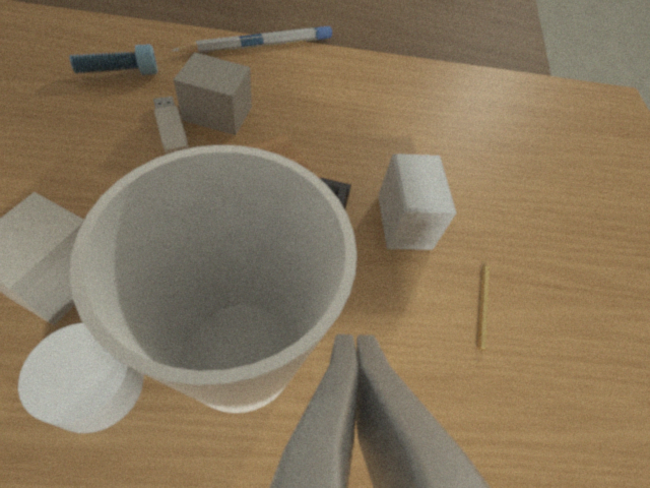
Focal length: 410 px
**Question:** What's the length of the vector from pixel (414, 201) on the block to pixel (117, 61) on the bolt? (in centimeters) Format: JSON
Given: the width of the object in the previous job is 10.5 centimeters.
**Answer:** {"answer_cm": 21.8}

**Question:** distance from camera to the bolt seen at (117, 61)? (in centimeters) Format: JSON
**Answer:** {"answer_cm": 26.8}

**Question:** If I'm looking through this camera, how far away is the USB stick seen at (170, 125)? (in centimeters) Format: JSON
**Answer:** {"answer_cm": 24.7}

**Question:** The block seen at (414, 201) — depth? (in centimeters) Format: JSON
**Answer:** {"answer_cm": 20}

